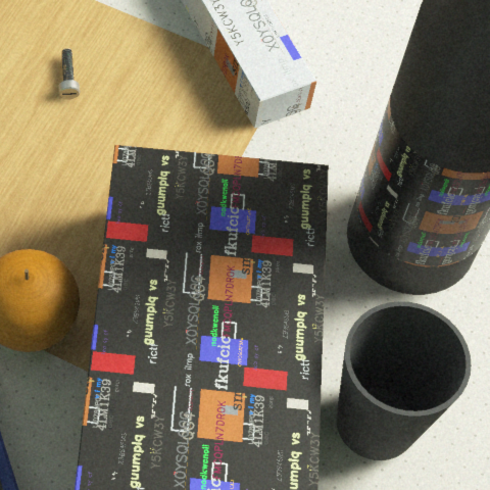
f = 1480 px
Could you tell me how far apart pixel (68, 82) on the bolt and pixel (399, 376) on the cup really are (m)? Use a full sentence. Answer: As the crow flies, pixel (68, 82) on the bolt to pixel (399, 376) on the cup is 0.313 m.
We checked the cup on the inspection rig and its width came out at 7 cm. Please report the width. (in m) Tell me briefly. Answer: The width across the cup works out to 0.07 m.
